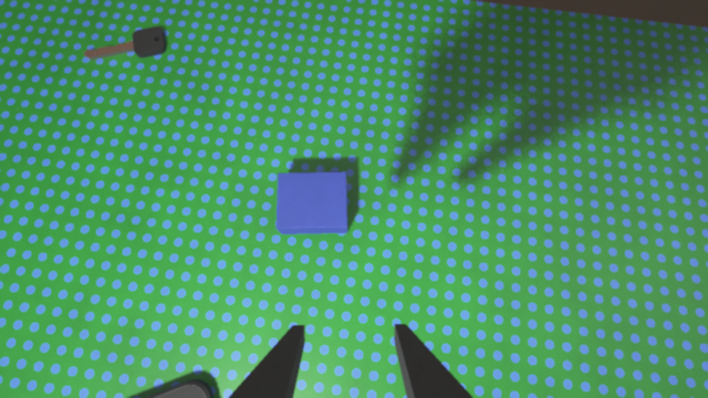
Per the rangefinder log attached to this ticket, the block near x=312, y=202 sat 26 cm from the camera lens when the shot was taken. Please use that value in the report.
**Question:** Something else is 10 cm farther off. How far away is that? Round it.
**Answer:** That would be 36 cm.

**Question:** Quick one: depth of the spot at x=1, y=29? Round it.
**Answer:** 32 cm.

